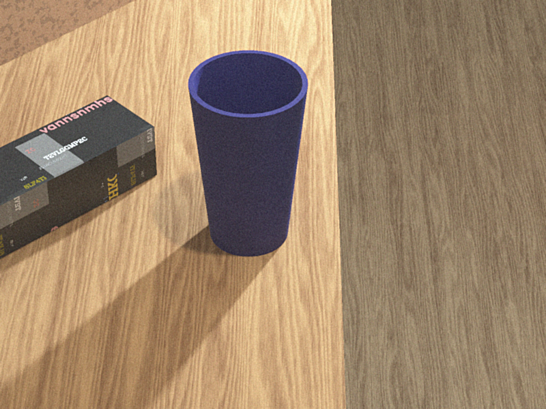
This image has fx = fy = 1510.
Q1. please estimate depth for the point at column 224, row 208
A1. 33 inches

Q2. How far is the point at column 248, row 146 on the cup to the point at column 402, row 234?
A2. 61 inches

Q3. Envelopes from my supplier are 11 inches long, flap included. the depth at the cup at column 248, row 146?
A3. 32 inches

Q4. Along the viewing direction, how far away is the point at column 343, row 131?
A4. 101 inches

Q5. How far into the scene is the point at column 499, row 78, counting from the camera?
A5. 106 inches

